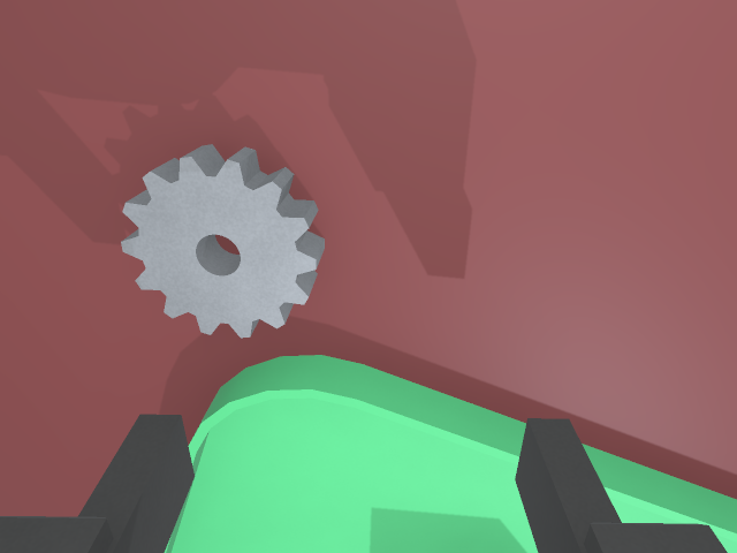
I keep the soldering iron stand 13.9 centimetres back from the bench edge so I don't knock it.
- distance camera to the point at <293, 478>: 17.3 centimetres
